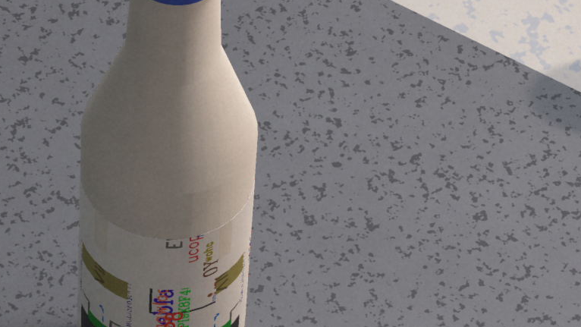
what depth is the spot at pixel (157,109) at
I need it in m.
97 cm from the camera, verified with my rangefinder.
0.97 m
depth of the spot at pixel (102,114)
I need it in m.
0.98 m
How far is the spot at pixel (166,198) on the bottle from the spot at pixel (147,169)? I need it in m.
0.01 m
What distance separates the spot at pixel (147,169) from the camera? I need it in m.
0.98 m
